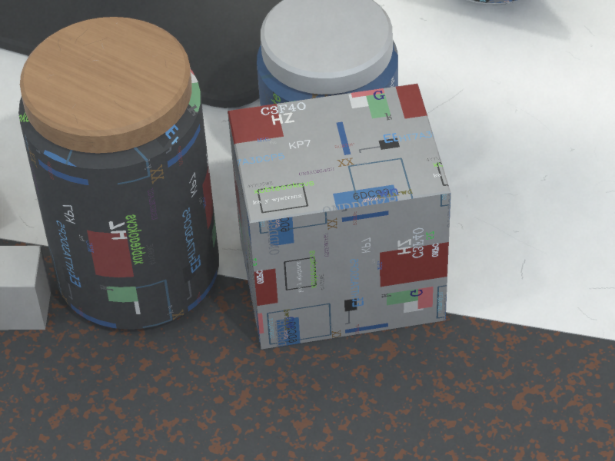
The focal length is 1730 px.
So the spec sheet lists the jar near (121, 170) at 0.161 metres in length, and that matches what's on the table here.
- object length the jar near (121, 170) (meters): 0.161
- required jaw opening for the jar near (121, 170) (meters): 0.084
